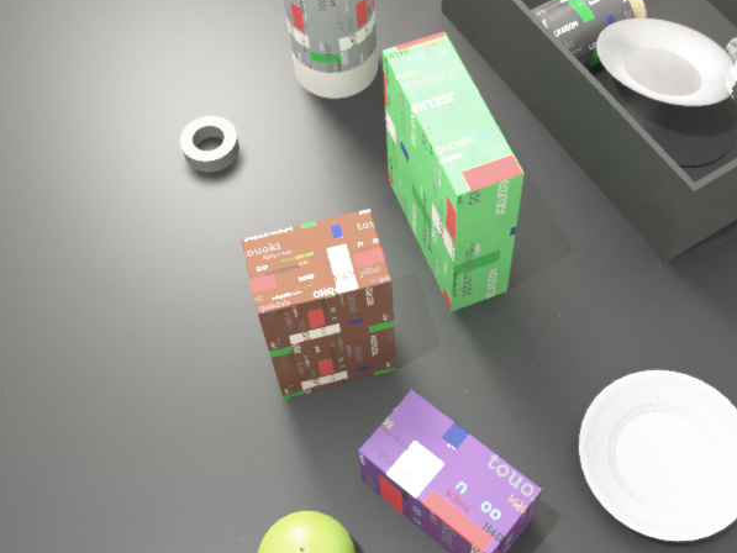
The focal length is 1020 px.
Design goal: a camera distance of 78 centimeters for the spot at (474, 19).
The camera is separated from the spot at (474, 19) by 105 centimeters.
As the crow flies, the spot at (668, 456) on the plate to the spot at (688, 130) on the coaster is 35 centimeters.
